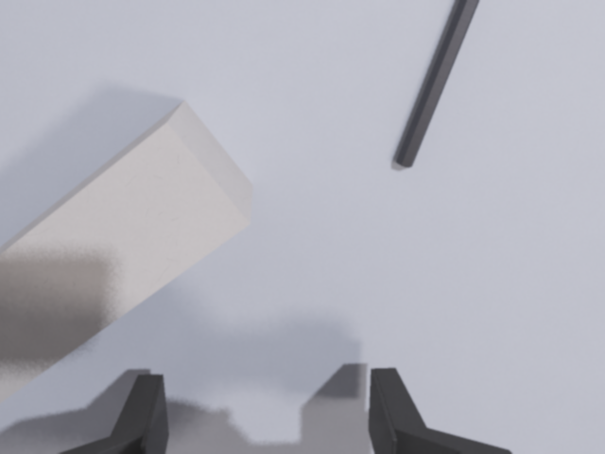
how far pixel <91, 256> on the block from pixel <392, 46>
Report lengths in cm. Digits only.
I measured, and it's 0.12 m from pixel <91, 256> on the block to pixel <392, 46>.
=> 12
